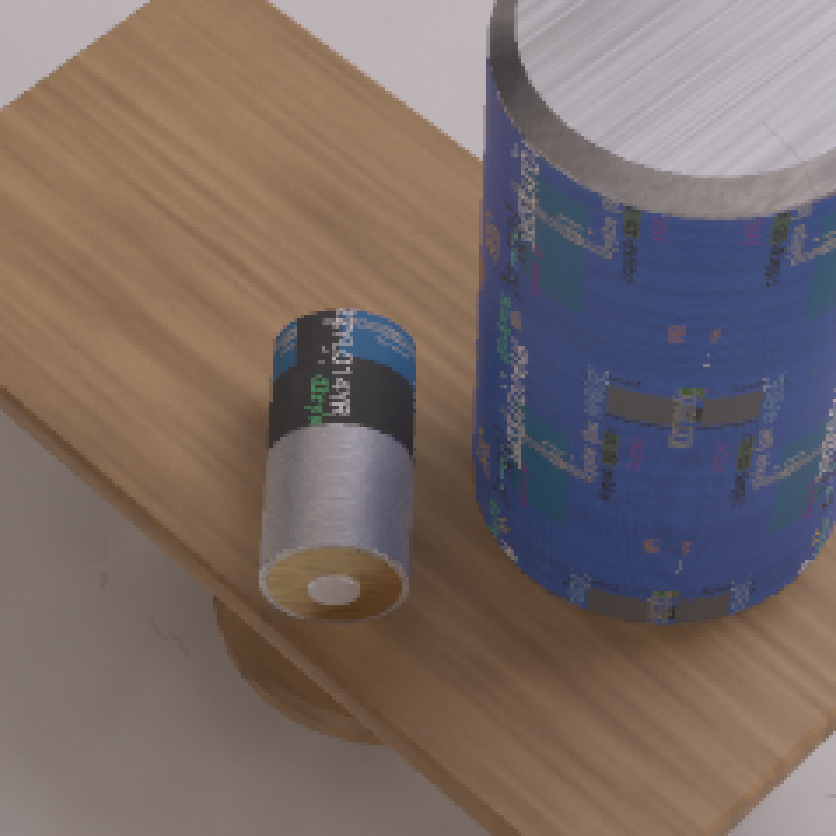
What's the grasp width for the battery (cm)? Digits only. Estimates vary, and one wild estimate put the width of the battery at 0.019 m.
2.5
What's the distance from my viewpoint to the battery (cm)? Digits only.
56.4
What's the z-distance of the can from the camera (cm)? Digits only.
48.4
